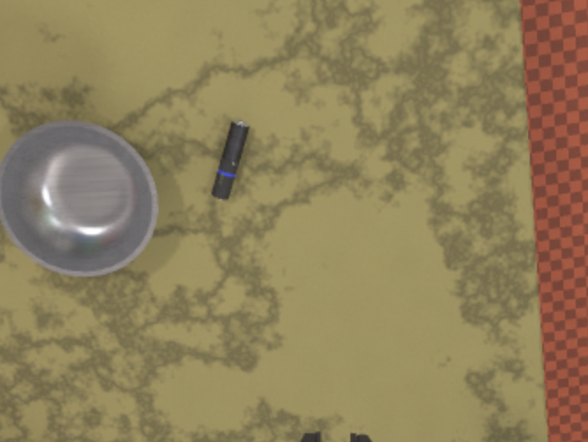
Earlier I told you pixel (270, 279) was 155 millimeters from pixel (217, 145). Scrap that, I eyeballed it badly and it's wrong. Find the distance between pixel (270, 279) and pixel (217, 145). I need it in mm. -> 87
